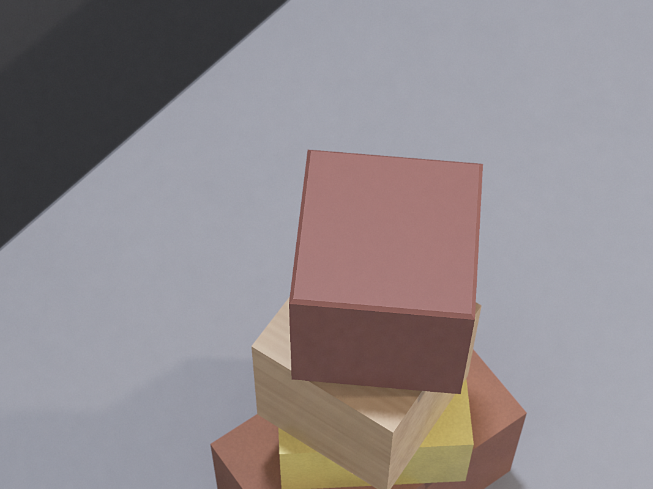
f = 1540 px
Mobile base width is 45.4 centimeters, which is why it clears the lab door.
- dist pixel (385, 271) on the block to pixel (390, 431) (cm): 4.7
